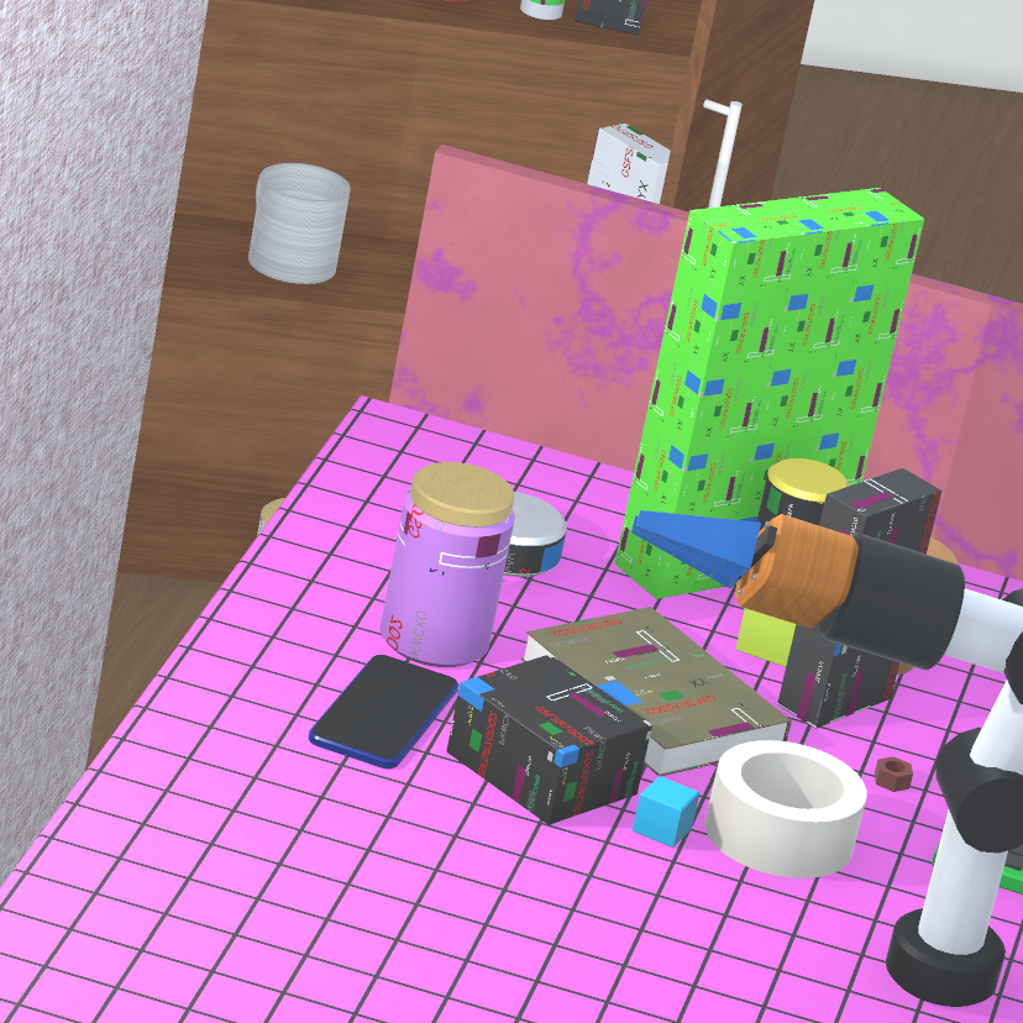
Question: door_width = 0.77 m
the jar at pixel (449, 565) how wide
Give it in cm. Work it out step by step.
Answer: Depth ~ 355.6 cm
Endpoints: (394, 554), (502, 575)
Apparent size = sqrt((502 - 394)**2 + (575 - 554)**2) = 110 px
Focal length ~ 4750 px
Real size = depth * apparent size / focal length = 355.6 * 110 / 4750 = 8.2 cm
